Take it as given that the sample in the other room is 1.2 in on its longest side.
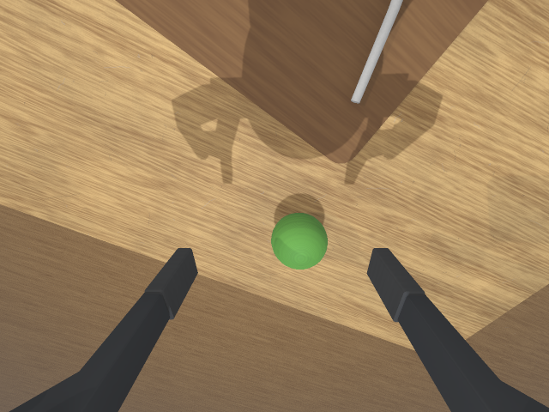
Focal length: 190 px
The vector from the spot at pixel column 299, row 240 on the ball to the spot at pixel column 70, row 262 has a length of 66.2 in.
